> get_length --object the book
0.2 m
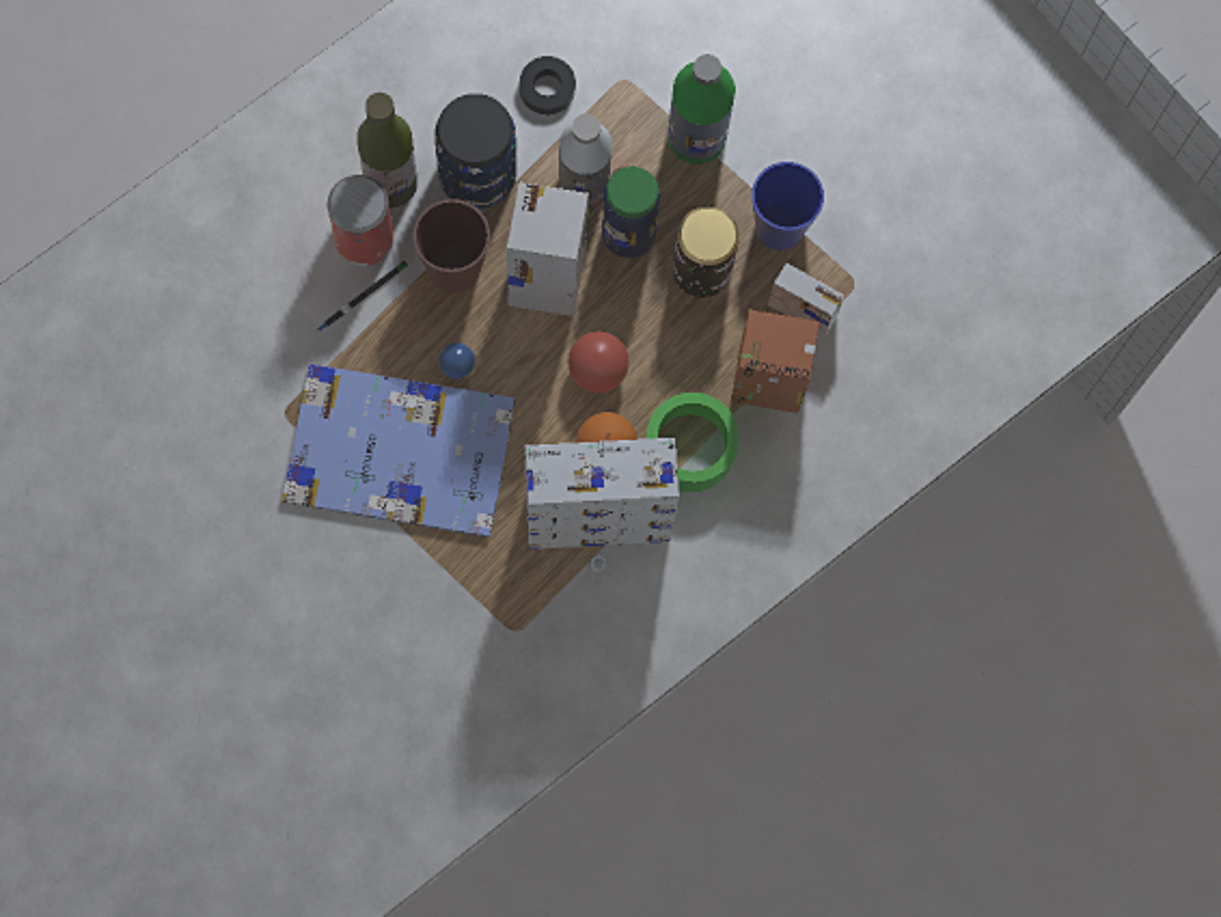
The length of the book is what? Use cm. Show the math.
Real size = 20.0 cm (from the question)
There's nothing to calculate: the length is 20.0 cm.
